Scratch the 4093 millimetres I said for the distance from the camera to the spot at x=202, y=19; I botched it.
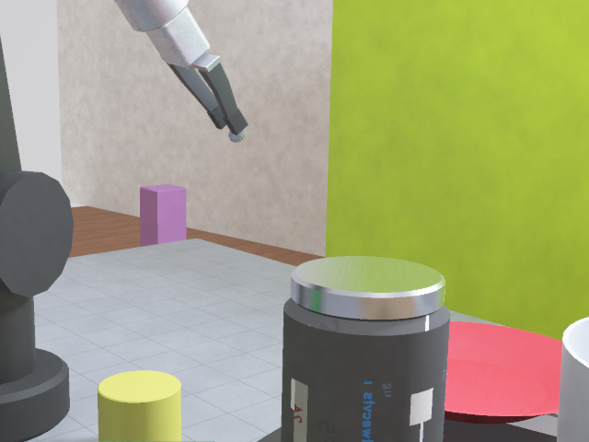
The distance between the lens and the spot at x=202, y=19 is 4354 millimetres.
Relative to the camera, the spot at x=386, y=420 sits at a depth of 411 millimetres.
